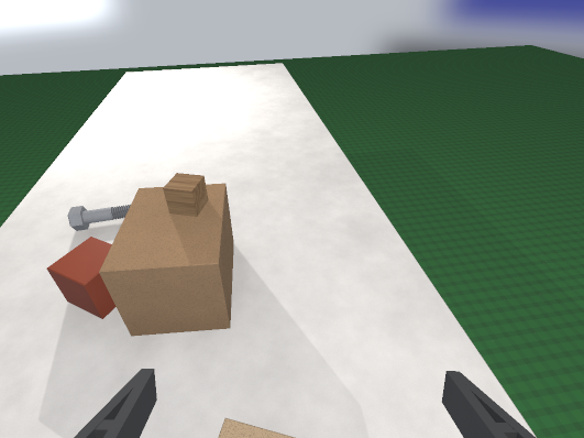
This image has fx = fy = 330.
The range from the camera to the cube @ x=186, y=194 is 33 centimeters.
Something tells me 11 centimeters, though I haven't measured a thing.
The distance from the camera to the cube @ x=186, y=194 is 33 centimeters.
